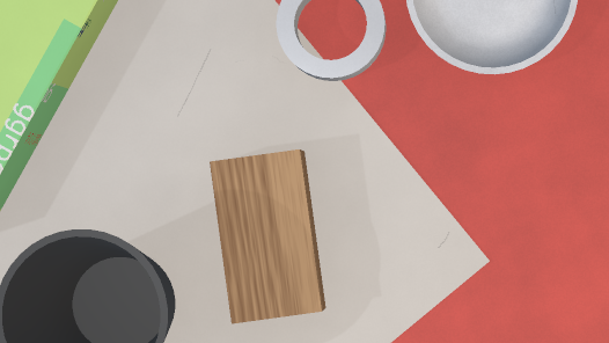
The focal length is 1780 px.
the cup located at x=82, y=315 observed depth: 31.7 inches
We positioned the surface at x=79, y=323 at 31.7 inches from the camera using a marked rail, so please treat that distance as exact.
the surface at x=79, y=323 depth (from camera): 31.7 inches
